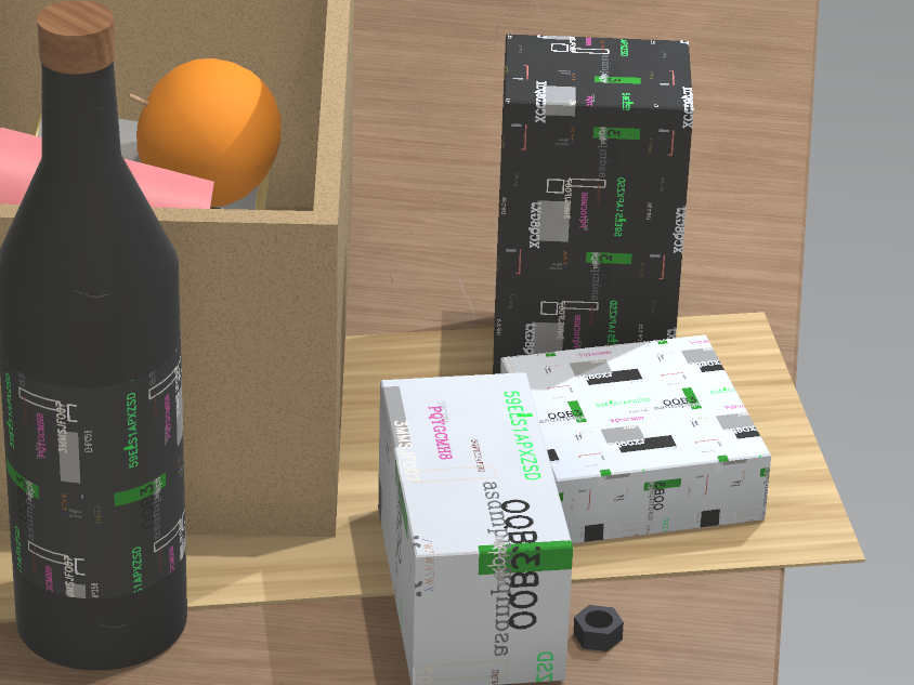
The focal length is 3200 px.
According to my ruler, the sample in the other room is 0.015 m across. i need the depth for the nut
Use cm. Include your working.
True size ≈ 2.1 cm
Edge pixels: (574, 625), (622, 630)
Size in pixels = √((622 - 574)² + (630 - 625)²) = 48 px
Distance = focal length · true size / size in pixels = 3200 · 2.1 / 48 = 140.0 cm
